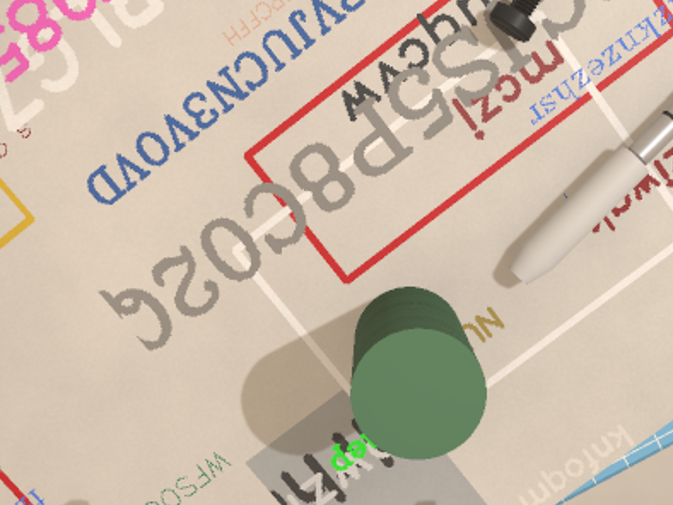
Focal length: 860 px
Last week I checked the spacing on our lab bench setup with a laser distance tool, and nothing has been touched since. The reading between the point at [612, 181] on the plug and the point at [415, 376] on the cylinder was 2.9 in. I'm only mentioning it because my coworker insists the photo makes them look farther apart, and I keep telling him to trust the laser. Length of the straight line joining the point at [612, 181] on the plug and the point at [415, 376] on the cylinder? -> 2.9 in
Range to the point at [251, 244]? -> 8.8 in
